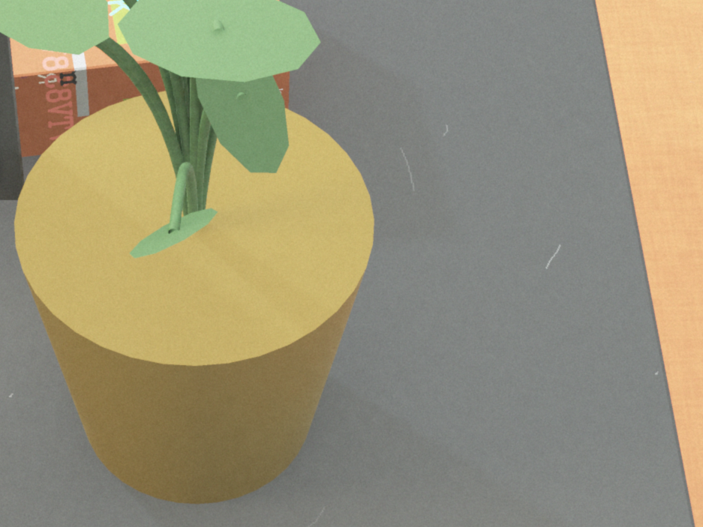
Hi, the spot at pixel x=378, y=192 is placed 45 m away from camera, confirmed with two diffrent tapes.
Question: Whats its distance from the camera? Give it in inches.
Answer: 45 m can't be right. It looks like about 45.1 in.

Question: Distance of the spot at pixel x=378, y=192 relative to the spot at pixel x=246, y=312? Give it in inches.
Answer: 8.7 in.

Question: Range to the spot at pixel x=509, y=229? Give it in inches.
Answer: 44.6 in.

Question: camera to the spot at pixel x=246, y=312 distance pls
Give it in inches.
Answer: 36.8 in.

